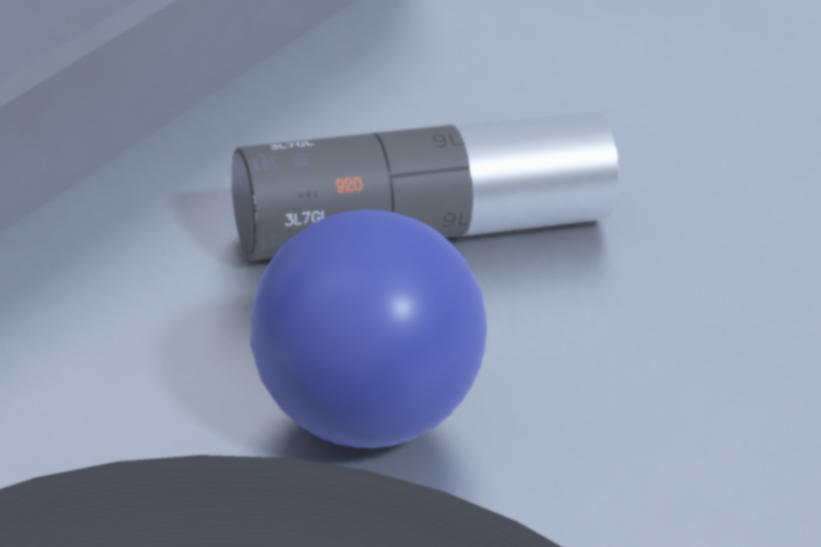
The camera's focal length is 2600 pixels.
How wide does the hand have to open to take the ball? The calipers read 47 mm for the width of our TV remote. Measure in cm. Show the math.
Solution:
Depth ≈ 42.9 cm
Edges: (250, 328), (486, 328)
Size in the image = 486 − 250 = 236 px
Physical size = depth × size in the image ÷ focal length = 42.9 × 236 ÷ 2600 = 3.9 cm
